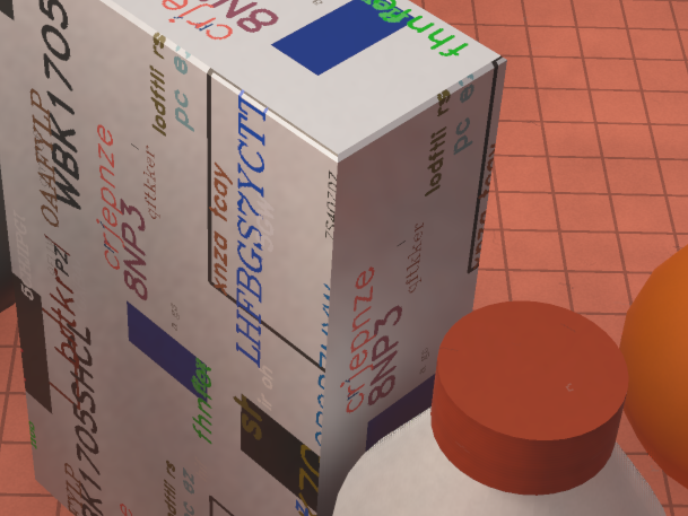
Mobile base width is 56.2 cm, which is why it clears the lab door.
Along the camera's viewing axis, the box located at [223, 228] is 31.2 cm out.
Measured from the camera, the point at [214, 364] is 33.8 cm away.
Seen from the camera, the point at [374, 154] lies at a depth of 28.4 cm.
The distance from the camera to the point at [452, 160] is 30.3 cm.
